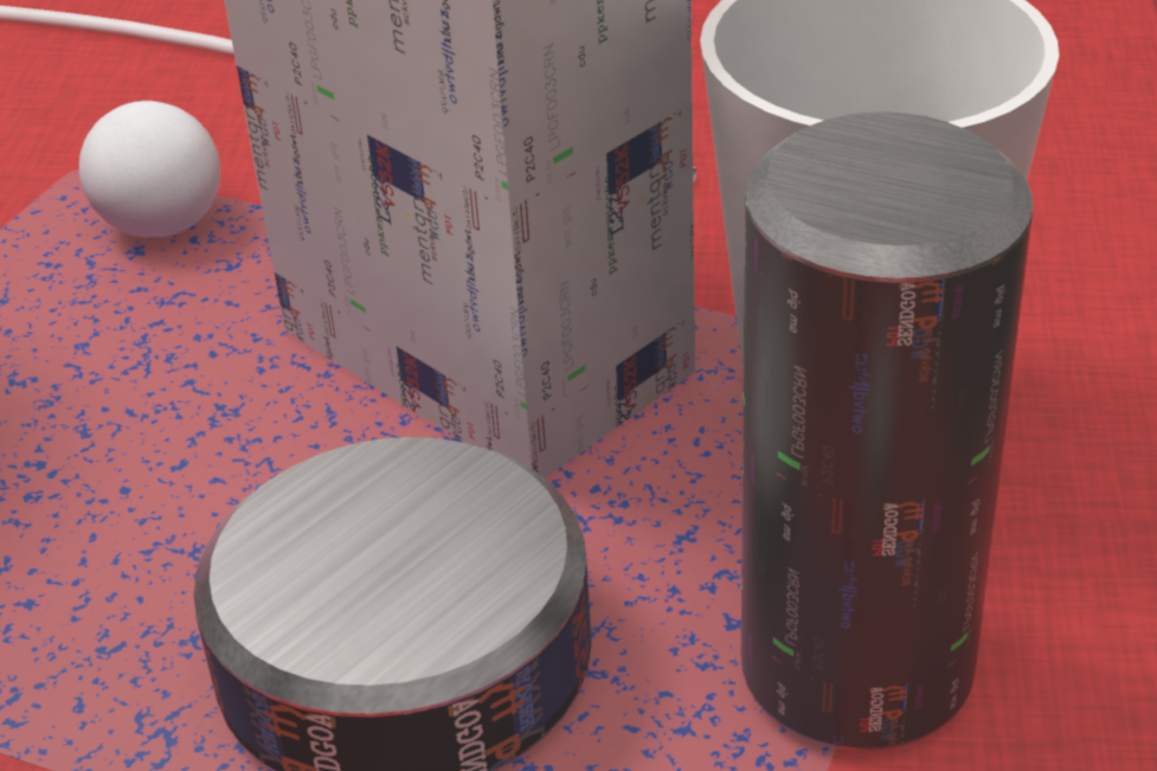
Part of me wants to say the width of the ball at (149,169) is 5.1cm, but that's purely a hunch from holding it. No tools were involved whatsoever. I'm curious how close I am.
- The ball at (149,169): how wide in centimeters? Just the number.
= 3.9
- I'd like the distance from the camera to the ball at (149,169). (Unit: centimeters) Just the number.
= 54.2
